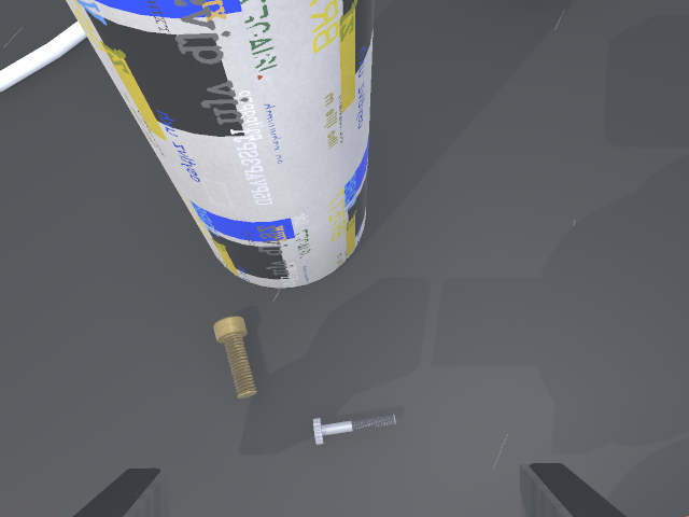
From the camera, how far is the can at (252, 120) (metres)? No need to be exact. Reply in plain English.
The distance between the lens and the can at (252, 120) is 0.1 m.
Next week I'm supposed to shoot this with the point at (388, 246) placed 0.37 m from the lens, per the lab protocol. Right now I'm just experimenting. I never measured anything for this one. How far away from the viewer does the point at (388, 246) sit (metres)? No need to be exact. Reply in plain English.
In camera coordinates, the point at (388, 246) has a depth of 0.19 m.
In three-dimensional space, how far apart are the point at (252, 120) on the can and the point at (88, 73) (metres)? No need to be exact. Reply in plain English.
Between the point at (252, 120) on the can and the point at (88, 73), the distance is 0.15 m.
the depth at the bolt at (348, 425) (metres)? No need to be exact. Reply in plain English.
The range from the camera to the bolt at (348, 425) is 0.17 m.
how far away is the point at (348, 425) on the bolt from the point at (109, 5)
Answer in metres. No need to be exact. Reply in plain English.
Straight-line distance, the point at (348, 425) on the bolt to the point at (109, 5): 0.12 m.
